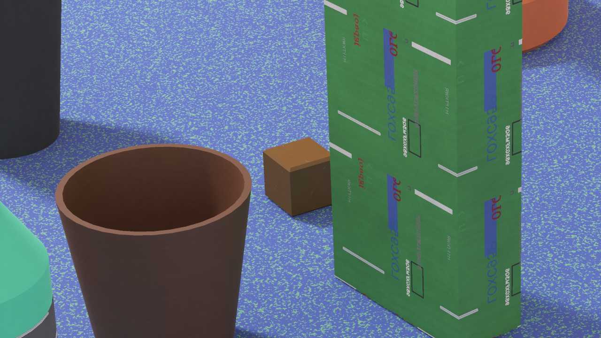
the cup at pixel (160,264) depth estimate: 867 mm
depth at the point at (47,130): 1100 mm
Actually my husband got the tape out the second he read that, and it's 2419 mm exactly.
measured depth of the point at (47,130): 2419 mm
